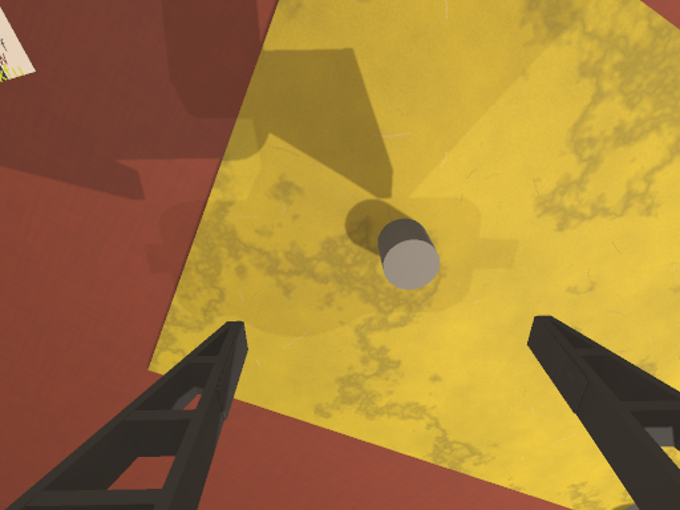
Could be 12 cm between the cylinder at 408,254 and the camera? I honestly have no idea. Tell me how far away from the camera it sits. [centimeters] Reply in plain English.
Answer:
Close to 15 cm.
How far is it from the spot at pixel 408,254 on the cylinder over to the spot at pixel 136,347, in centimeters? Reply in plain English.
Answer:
Roughly 16 cm.
